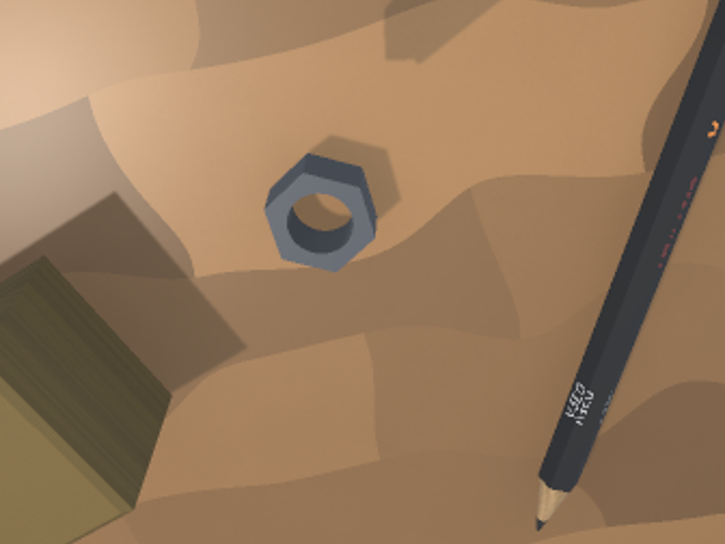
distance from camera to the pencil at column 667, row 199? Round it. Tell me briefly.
18 cm or so.
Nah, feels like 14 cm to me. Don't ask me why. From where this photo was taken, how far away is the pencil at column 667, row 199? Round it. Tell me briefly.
Around 18 cm.
